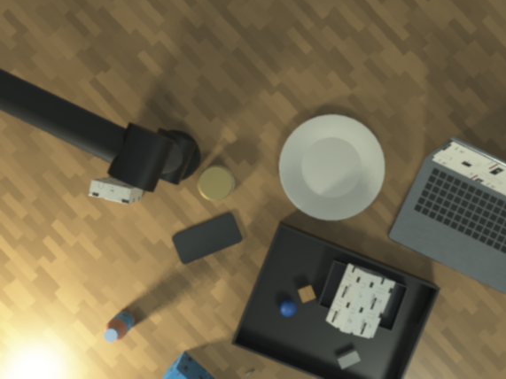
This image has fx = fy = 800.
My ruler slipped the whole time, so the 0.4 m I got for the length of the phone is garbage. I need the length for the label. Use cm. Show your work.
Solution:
Depth ~ 191.4 cm
Edge pixels: (176, 251), (237, 226)
Span in pixels = sqrt((237 - 176)**2 + (251 - 226)**2) = 66 px
True span = depth * span in pixels / focal length = 191.4 * 66 / 800 = 15.8 cm
